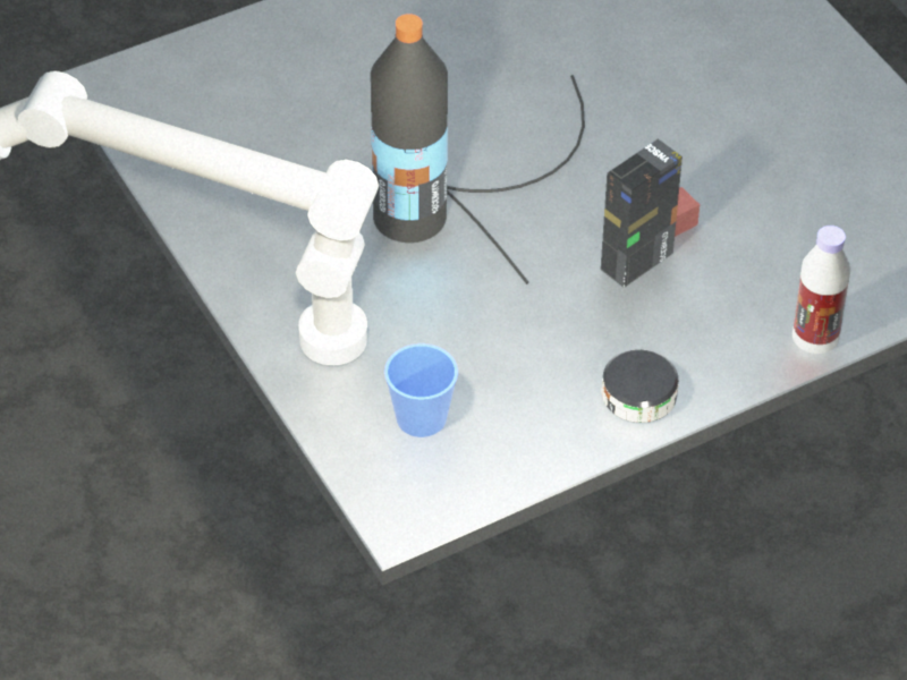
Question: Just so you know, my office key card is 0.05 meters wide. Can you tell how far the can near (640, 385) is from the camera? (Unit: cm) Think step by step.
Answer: Real size ≈ 8.3 cm
Opposite edges: (602, 385), (677, 385)
Apparent size = 677 − 602 = 75 px
Focal length ≈ 2800 px
Depth = focal length × real size / apparent size = 2800 × 8.3 / 75 = 309.9 cm
